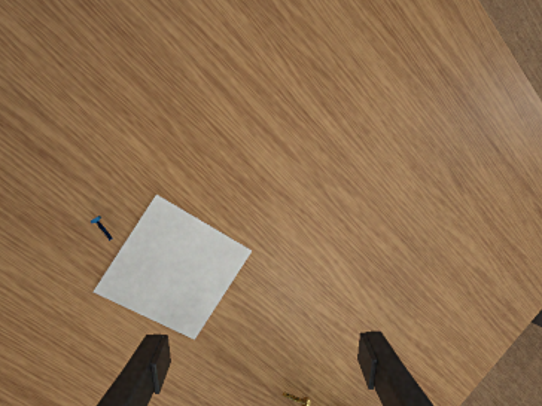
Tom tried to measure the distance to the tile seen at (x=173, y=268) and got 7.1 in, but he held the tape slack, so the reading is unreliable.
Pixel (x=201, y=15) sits 11.3 in from the camera.
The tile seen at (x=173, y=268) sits 12 in from the camera.
